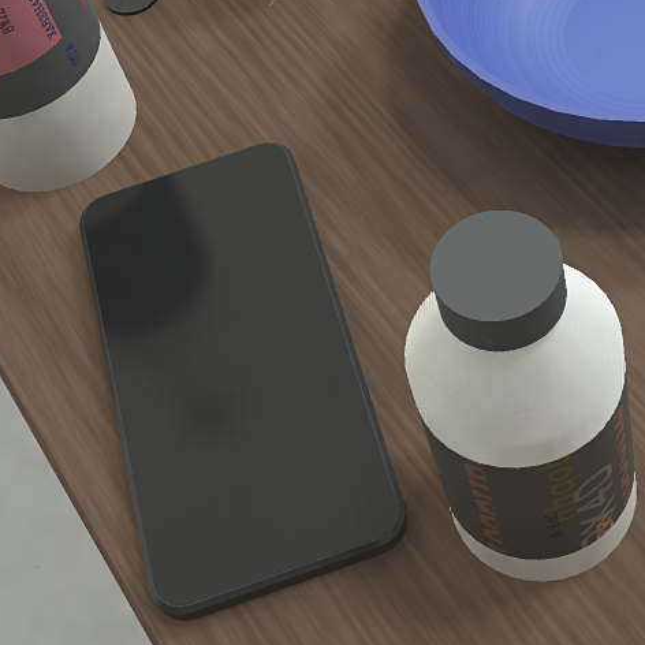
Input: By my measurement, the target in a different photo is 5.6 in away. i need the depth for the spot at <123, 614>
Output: About 45 in.
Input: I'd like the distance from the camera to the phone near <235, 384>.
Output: About 18.3 in.
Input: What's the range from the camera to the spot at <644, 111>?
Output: About 19.3 in.
